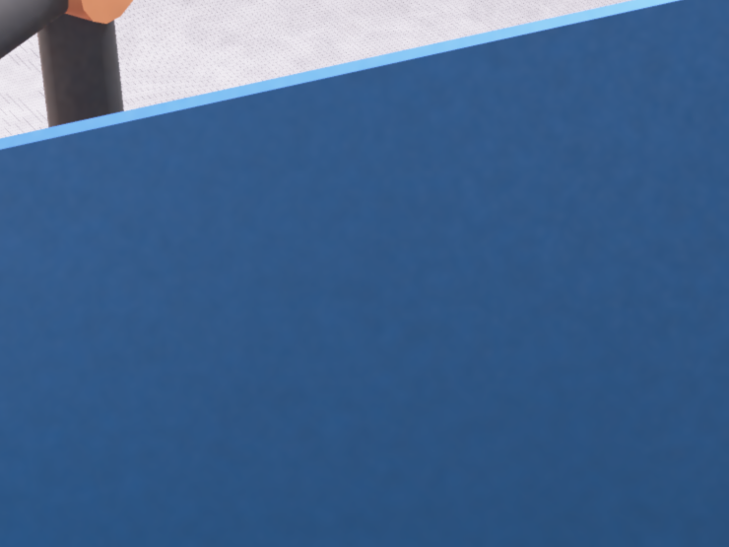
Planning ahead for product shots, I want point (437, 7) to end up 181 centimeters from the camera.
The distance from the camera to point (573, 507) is 327 centimeters.
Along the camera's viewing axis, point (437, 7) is 613 centimeters out.
